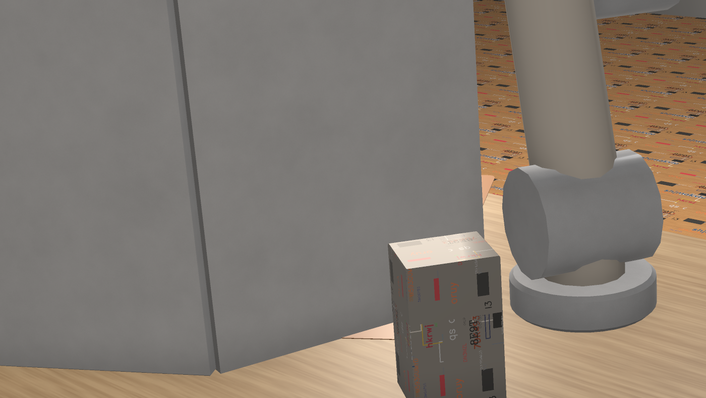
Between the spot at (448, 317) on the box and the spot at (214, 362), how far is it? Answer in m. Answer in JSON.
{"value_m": 0.238}
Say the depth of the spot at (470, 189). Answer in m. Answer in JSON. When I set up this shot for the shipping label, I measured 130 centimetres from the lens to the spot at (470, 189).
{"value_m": 1.3}
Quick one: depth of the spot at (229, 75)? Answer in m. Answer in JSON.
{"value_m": 1.15}
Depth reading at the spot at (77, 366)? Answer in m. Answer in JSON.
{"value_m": 1.24}
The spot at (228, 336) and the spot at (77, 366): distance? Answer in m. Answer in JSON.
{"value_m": 0.147}
